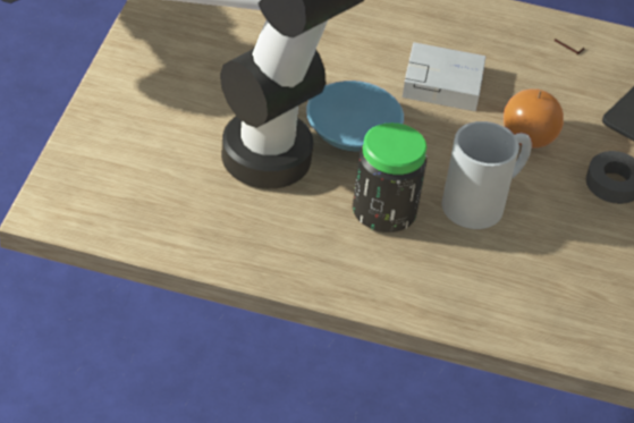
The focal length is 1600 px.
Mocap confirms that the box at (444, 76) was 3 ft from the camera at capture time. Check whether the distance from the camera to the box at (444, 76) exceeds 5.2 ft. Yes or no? no
